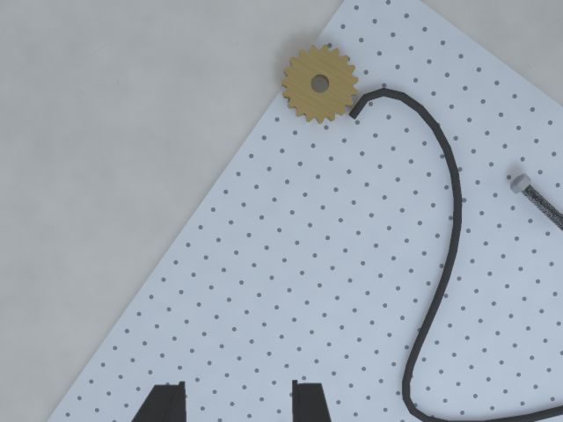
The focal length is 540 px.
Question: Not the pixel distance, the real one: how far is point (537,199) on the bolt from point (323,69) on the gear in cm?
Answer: 16.8

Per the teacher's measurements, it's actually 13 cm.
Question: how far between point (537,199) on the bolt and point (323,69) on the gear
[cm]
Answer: 13

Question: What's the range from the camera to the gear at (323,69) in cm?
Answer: 27.6

